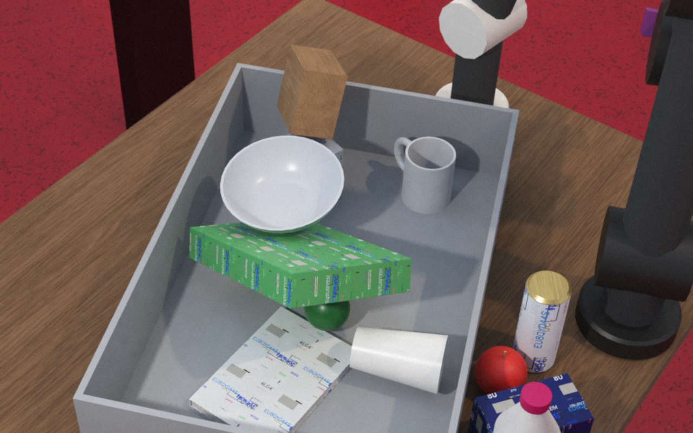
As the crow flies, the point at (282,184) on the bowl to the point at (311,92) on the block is 0.4 ft.
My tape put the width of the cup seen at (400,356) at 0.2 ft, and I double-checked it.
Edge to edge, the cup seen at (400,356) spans 0.2 ft.
